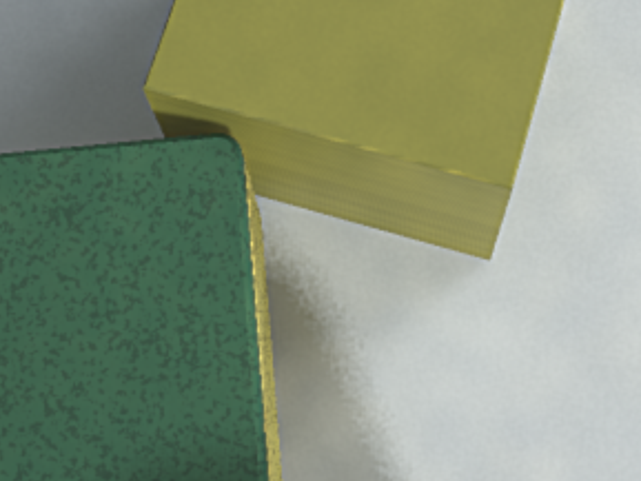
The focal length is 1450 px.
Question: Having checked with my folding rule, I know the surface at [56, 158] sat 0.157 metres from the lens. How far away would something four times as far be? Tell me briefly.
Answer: Going by the figure you gave, it's 0.628 metres.

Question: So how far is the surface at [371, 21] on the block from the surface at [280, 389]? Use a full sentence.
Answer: As the crow flies, the surface at [371, 21] on the block to the surface at [280, 389] is 0.049 metres.

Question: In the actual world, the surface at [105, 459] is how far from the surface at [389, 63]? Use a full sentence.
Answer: The Euclidean distance from the surface at [105, 459] to the surface at [389, 63] measures 0.051 metres.

